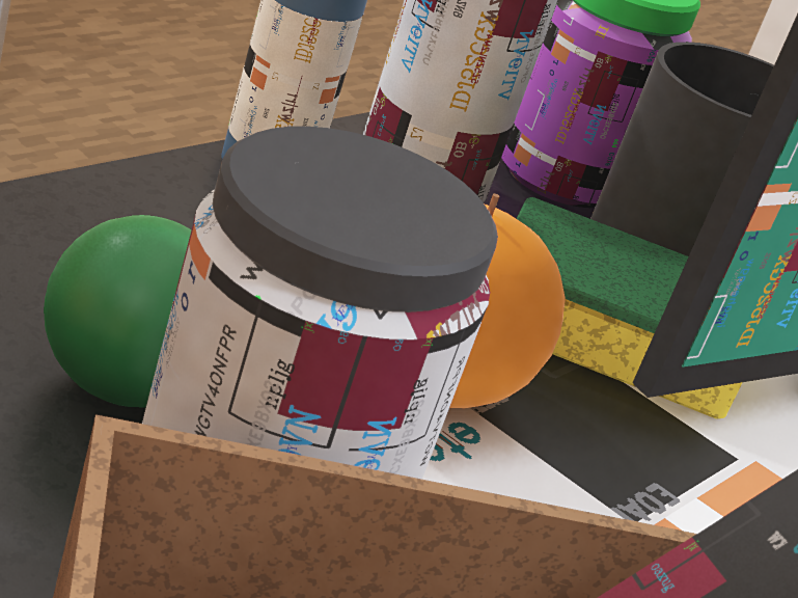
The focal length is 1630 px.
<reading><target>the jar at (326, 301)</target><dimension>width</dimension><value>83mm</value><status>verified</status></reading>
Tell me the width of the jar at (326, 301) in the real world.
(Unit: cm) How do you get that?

Actual size = 8.3 cm, as given
There's nothing to calculate: the width is 8.3 cm.
